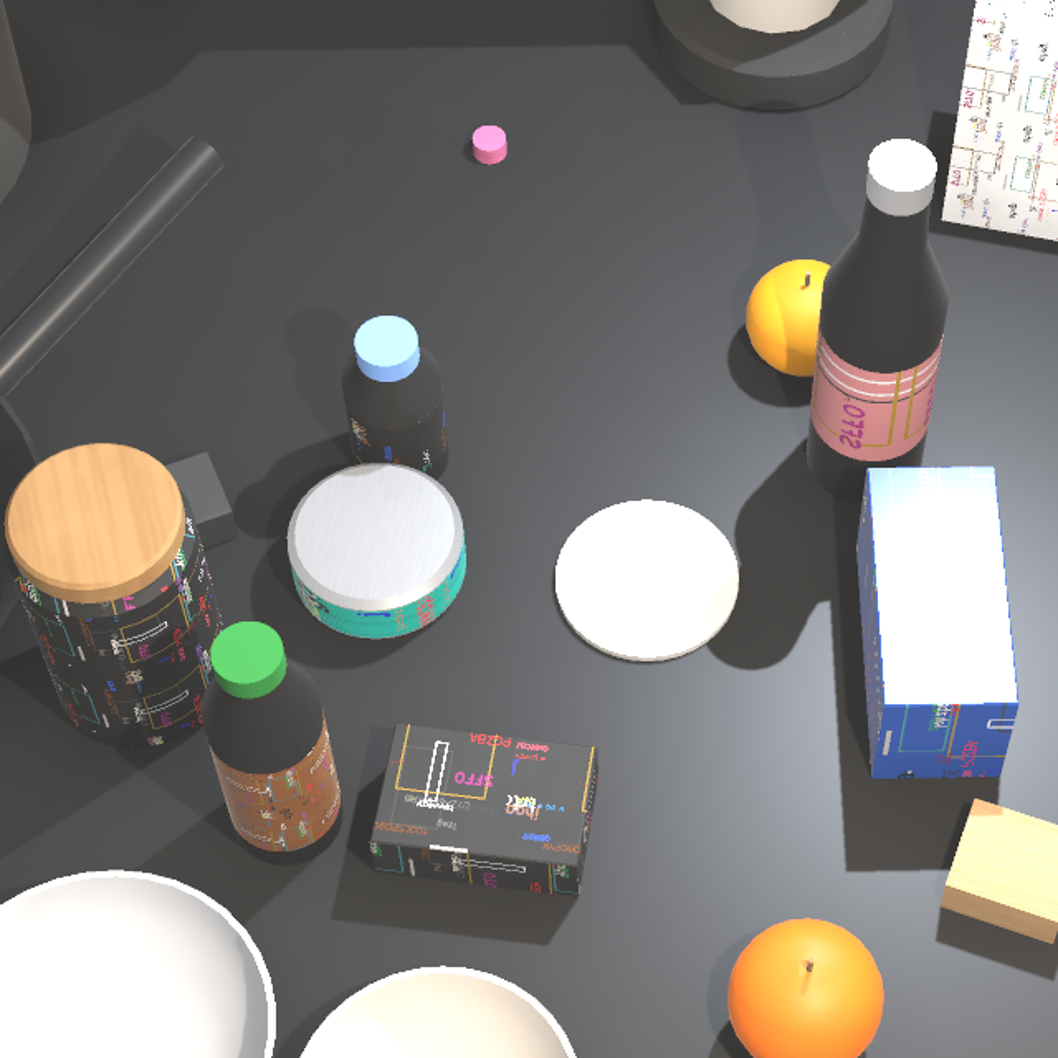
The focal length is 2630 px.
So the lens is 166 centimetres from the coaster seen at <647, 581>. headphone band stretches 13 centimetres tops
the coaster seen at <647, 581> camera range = 166 centimetres
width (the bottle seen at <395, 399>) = 6 centimetres
